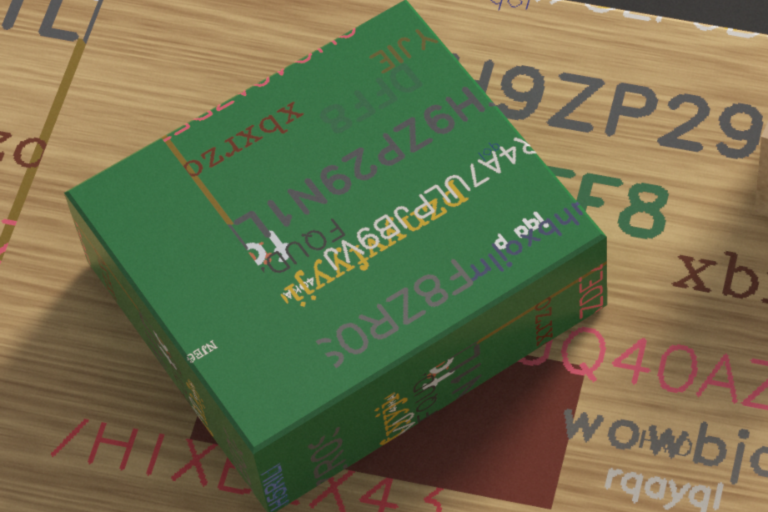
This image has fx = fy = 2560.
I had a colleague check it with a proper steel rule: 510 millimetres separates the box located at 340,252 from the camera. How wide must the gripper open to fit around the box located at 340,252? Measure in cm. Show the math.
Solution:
Distance ≈ 51.0 cm (given)
Opposite edges: (157, 359), (519, 133)
Size in the image = √((519 − 157)² + (359 − 133)²) = 427 px
True size = distance × size in the image ÷ focal length = 51.0 × 427 ÷ 2560 = 8.5 cm
